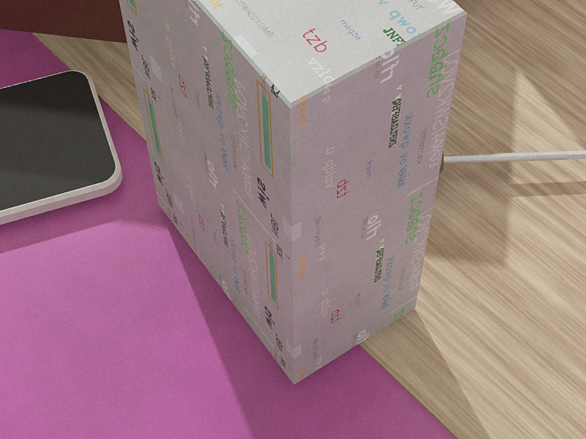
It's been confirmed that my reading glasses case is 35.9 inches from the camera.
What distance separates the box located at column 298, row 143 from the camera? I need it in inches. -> 11.2
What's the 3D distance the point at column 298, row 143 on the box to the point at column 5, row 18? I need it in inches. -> 10.4
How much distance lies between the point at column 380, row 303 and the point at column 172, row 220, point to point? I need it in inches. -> 3.9
